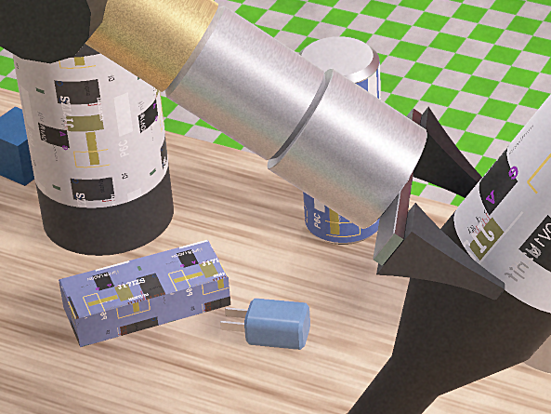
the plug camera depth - 43.2 inches.
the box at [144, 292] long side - 4 inches.
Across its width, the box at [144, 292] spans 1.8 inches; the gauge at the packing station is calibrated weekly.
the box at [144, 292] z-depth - 43.7 inches.
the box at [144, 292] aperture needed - 1.8 inches.
